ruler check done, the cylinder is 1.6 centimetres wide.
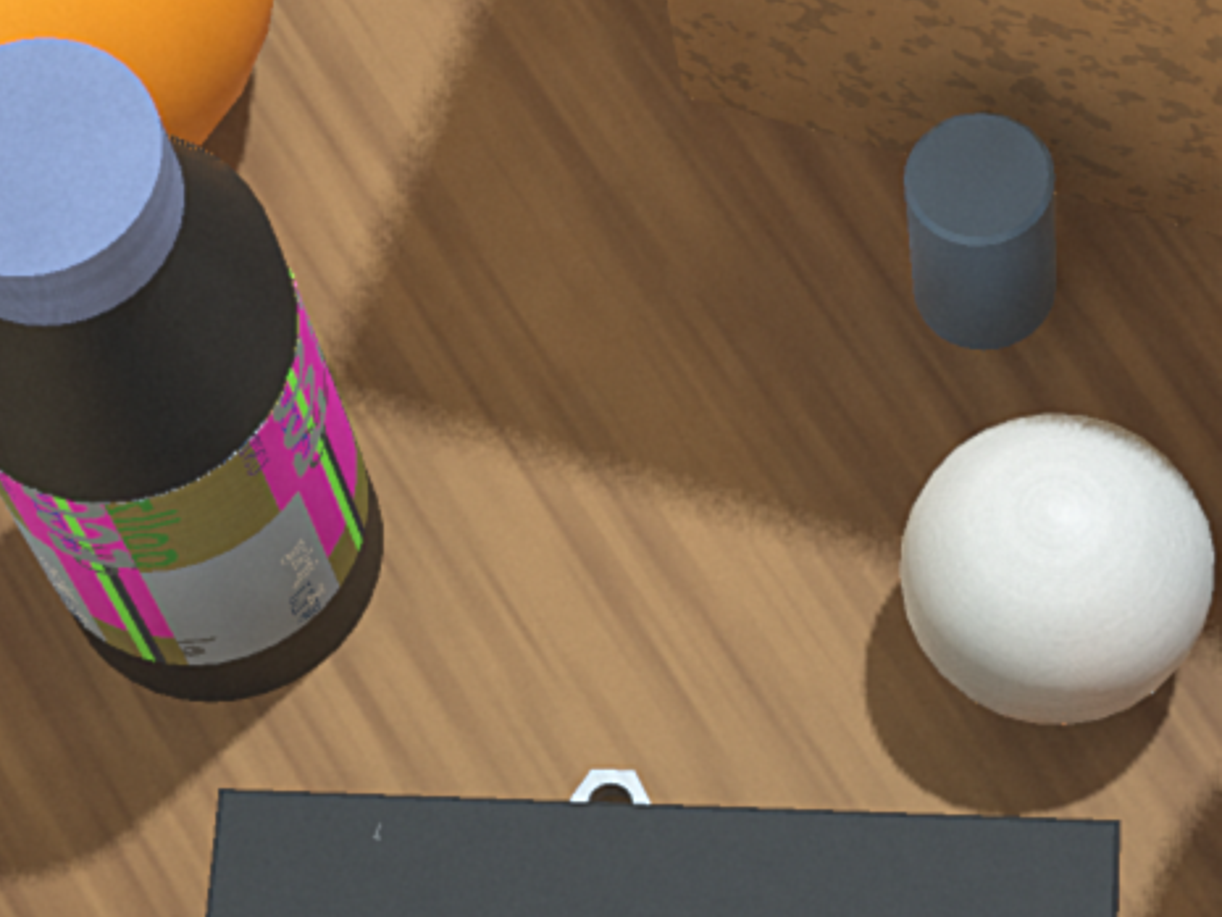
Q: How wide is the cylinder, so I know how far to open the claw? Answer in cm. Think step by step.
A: Physical size = 1.6 cm (as stated)
No estimate is needed, so the answer is 1.6 cm.
